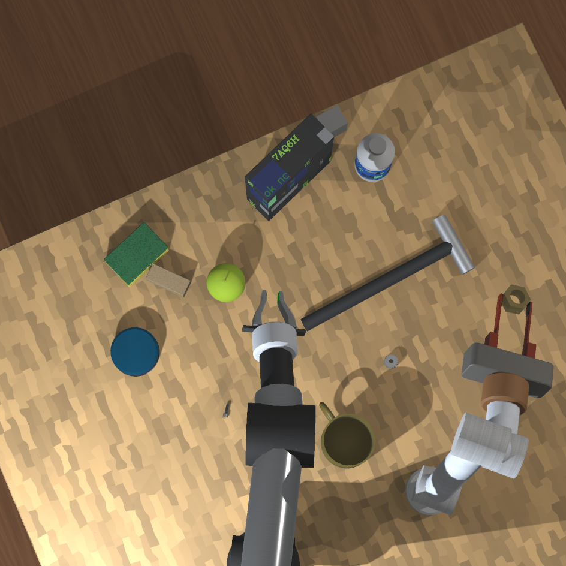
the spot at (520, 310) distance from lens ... 7.6 feet
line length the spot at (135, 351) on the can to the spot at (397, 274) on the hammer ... 1.6 feet
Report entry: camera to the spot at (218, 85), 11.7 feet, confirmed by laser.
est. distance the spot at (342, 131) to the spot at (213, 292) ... 1.2 feet
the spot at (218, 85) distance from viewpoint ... 11.7 feet
